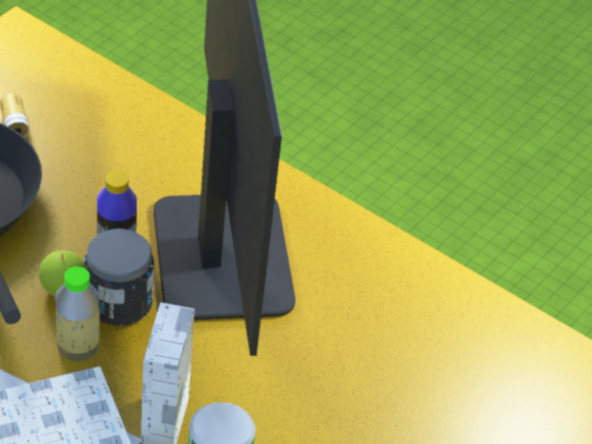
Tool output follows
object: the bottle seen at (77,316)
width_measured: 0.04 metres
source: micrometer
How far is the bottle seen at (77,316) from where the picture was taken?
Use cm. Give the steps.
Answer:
Real size = 4.0 cm (as stated)
Edges: (56, 314), (98, 313)
Size in the image = √((98 - 56)² + (314 - 313)²) = 42 px
Focal length ≈ 1590 px
Distance from the camera = focal length × real size / size in the image = 1590 × 4.0 / 42 = 151.4 cm
